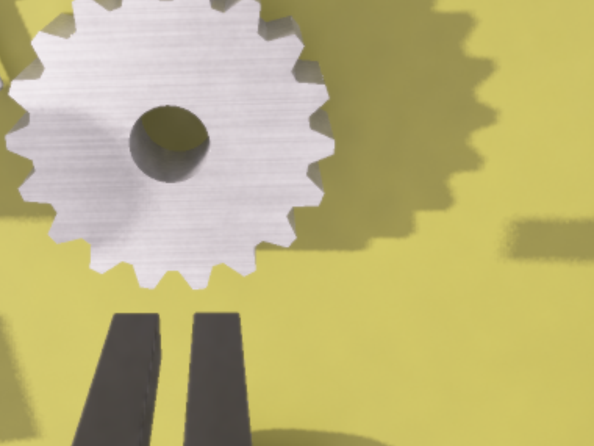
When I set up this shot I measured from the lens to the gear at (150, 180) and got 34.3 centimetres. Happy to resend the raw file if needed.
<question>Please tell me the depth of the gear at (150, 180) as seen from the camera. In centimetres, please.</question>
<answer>The gear at (150, 180) is at a depth of 34.3 centimetres.</answer>
